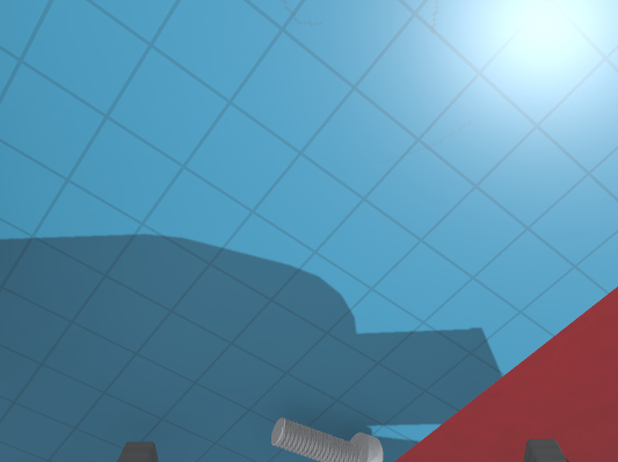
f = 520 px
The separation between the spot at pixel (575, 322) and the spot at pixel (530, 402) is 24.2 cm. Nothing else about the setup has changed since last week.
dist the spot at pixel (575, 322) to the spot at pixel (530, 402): 24.2 cm.
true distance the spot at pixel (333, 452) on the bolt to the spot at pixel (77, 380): 5.6 cm.
